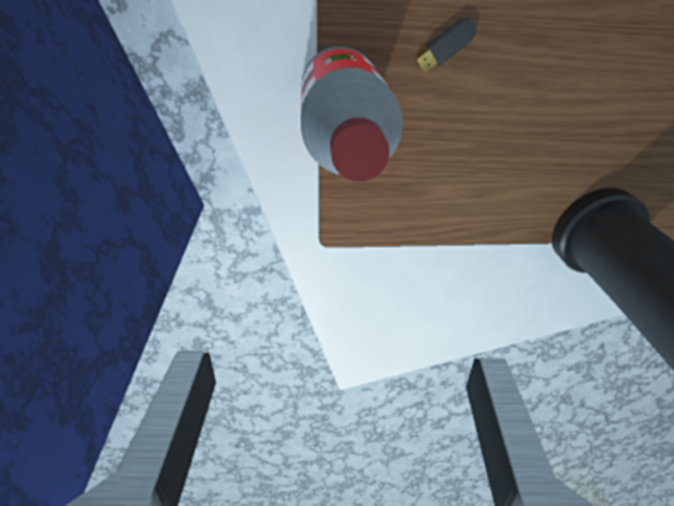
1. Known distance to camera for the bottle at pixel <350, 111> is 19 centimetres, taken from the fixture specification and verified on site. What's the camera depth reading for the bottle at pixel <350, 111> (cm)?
19 centimeters.
